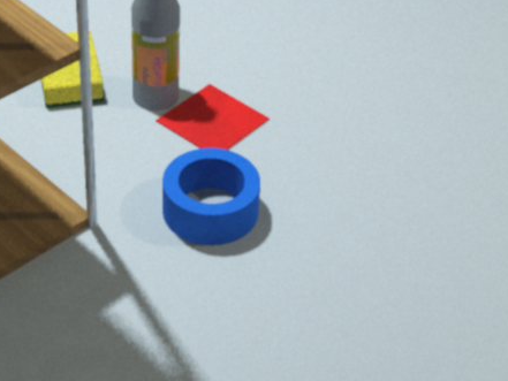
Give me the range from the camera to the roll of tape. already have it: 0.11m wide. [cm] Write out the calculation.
True span ≈ 11.0 cm (your figure)
Edges: (162, 196), (259, 196)
Span in pixels = 259 - 162 = 97 px
Focal length ≈ 1220 px
Depth = focal length * true span / span in pixels = 1220 * 11.0 / 97 = 138.4 cm
